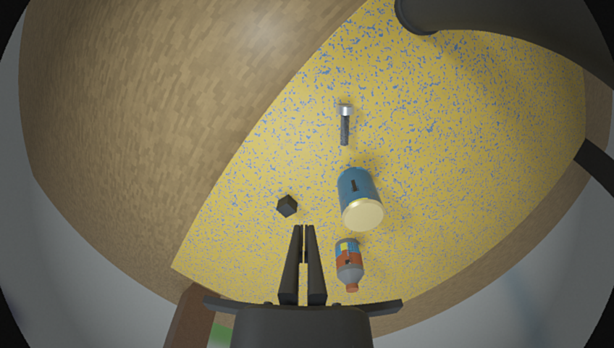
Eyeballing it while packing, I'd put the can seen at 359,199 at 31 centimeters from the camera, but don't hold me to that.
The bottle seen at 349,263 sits 44.1 centimeters from the camera.
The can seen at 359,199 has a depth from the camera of 30.7 centimeters.
